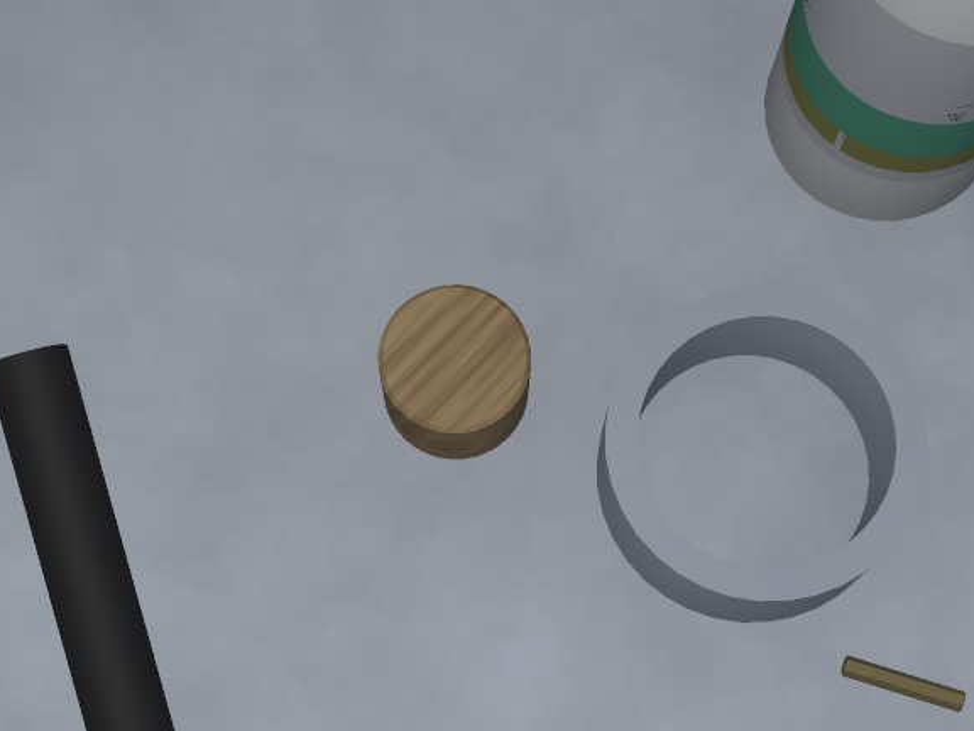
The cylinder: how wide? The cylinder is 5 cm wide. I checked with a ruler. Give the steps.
Physical size = 5.0 cm (given)
There's nothing to calculate: the width is 5.0 cm.
